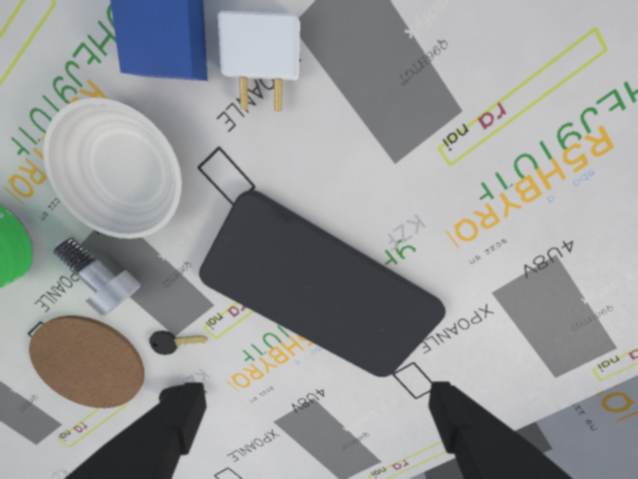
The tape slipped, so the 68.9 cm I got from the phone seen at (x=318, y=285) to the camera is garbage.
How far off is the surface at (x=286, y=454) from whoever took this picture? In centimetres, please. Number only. 29.5
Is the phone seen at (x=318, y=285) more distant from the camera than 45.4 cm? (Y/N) N.
